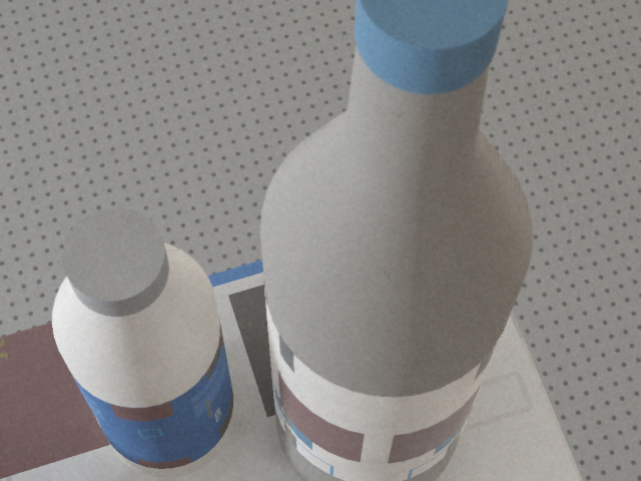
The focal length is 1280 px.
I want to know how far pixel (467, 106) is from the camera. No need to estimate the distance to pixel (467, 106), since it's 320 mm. 320 mm
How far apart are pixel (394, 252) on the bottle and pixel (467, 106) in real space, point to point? 64 mm
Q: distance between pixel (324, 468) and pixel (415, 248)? 211 mm
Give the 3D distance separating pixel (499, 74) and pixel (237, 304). 1392 mm
